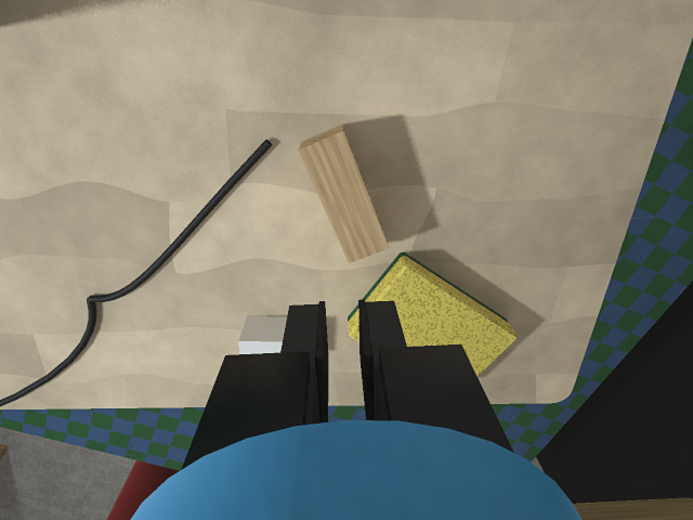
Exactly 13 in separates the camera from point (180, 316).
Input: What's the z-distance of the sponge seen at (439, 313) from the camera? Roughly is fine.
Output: approximately 12 in
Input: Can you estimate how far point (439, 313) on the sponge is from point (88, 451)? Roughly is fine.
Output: approximately 64 in
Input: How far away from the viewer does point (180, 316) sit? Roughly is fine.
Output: 13 in
